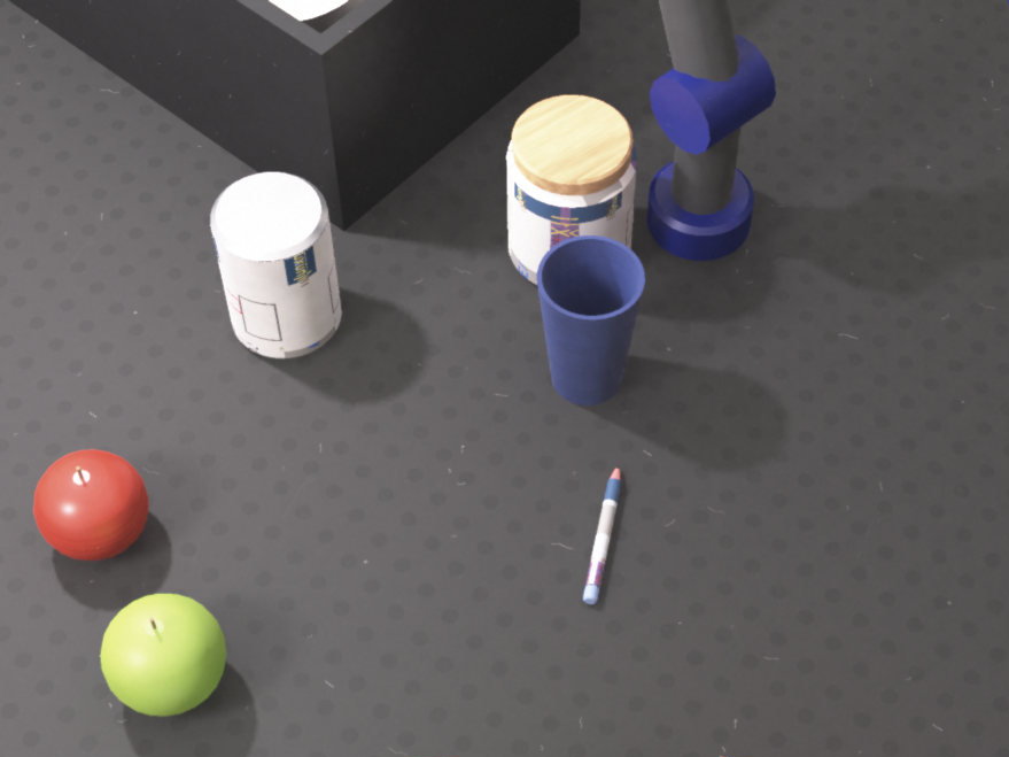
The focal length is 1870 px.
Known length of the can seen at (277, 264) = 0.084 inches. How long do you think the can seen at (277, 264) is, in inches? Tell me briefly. About 4.9 inches, going by the photo. Is 0.084 inches a typo?
